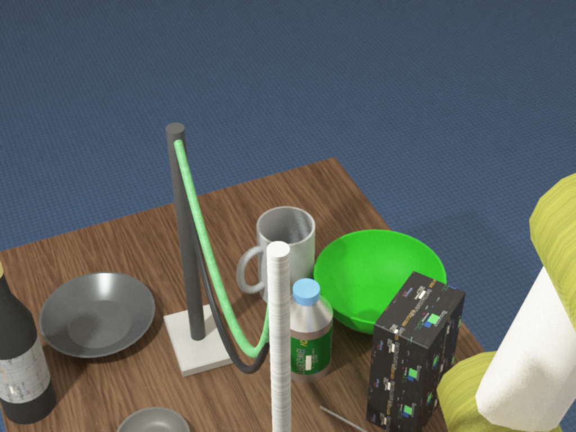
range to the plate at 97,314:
115.1 centimetres
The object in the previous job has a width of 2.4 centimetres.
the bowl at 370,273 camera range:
119.5 centimetres
